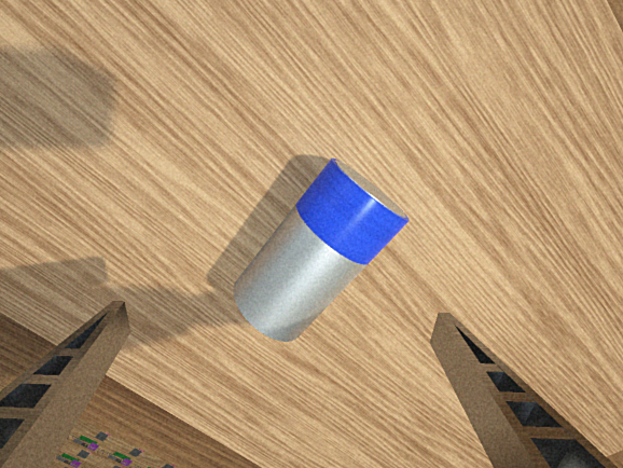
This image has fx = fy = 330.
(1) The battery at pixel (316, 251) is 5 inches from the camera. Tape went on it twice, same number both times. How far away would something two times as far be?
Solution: 10 inches
